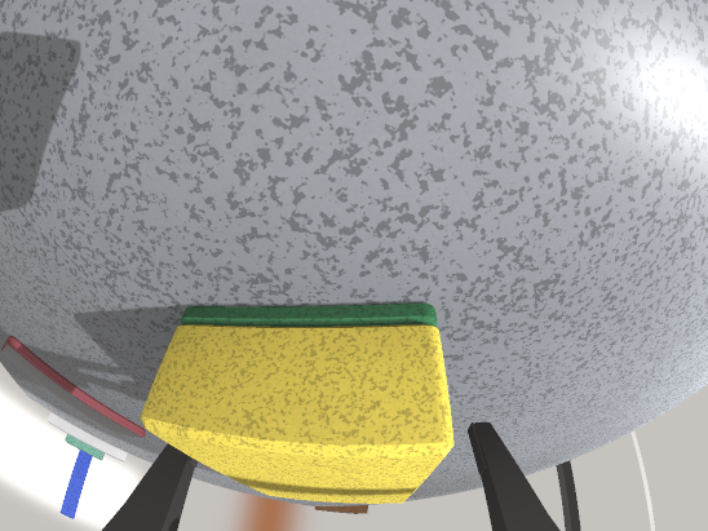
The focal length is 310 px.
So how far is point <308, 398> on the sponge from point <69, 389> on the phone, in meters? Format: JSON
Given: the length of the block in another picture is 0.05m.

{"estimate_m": 0.234}

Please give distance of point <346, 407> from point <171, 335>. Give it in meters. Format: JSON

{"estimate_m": 0.072}

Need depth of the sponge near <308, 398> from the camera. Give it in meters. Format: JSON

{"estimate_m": 0.06}

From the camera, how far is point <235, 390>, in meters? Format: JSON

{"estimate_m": 0.061}

